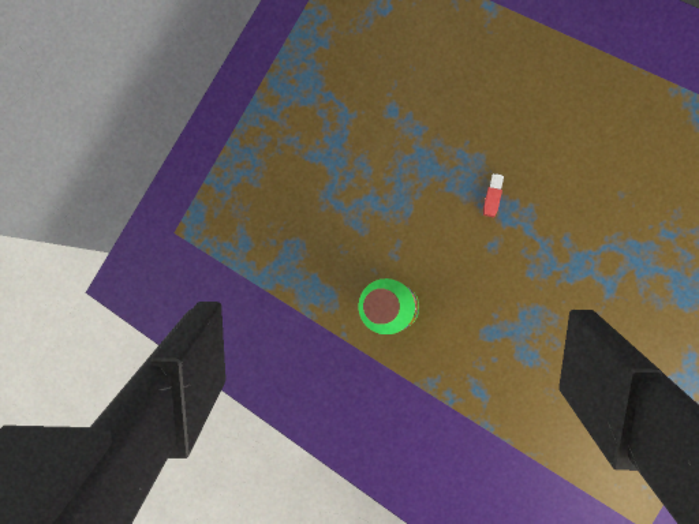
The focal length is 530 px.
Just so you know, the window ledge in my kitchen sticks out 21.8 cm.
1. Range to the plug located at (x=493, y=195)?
around 54.8 cm
